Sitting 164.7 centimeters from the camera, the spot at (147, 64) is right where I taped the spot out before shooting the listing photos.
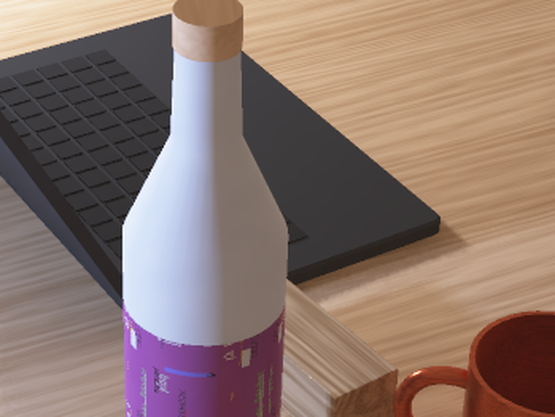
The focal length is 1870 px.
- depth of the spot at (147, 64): 164.7 centimeters
